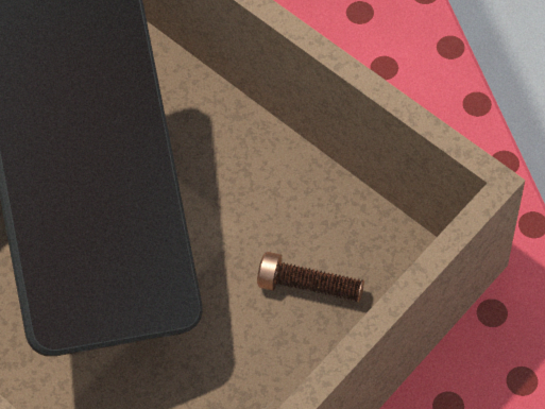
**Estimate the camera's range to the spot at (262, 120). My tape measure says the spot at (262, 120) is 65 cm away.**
The camera is separated from the spot at (262, 120) by 65 cm.

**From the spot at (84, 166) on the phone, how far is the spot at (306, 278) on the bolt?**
The distance from the spot at (84, 166) on the phone to the spot at (306, 278) on the bolt is 10.1 cm.

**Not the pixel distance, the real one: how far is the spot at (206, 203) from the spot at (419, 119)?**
The direct distance between the spot at (206, 203) and the spot at (419, 119) works out to 11.1 cm.

